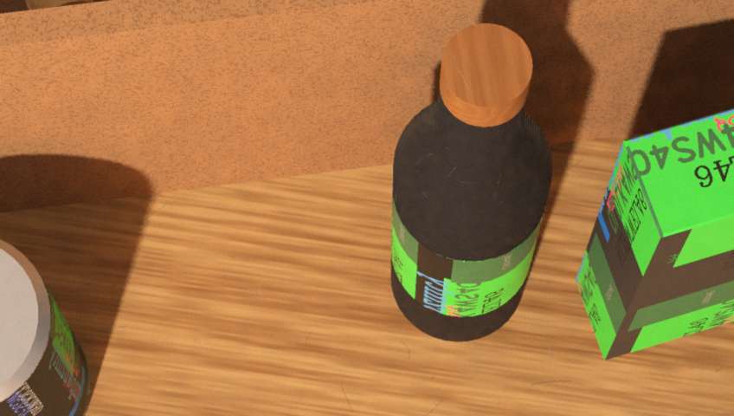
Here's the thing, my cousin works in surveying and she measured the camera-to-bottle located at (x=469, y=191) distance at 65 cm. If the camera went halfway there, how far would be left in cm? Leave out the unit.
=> 32.5
